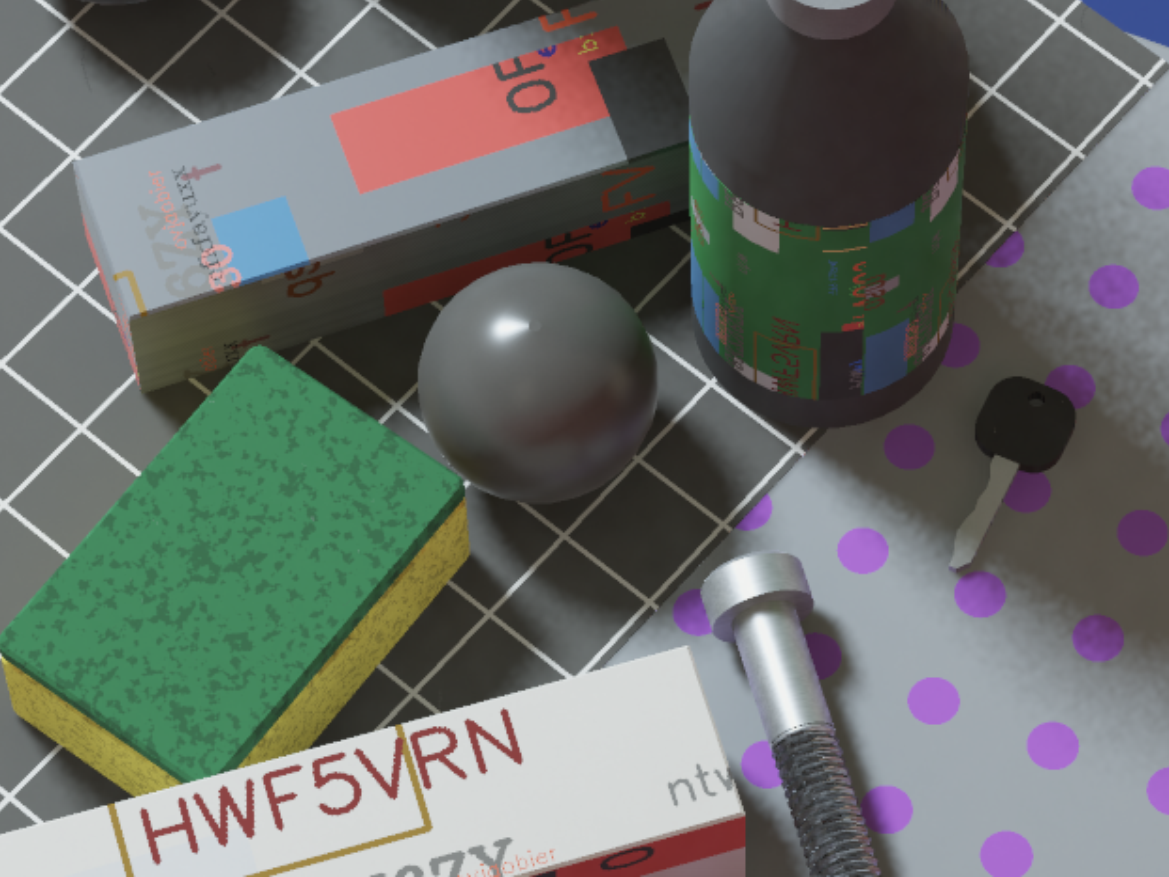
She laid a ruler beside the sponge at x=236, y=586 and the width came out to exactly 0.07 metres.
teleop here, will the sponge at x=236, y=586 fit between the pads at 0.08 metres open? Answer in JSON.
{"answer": true}
